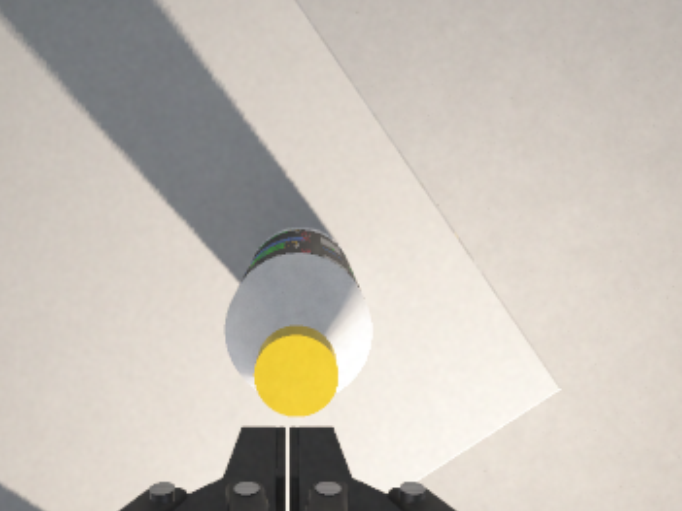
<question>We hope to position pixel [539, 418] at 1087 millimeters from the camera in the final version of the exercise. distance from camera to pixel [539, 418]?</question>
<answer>1375 millimeters.</answer>
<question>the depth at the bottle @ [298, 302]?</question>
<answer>246 millimeters.</answer>
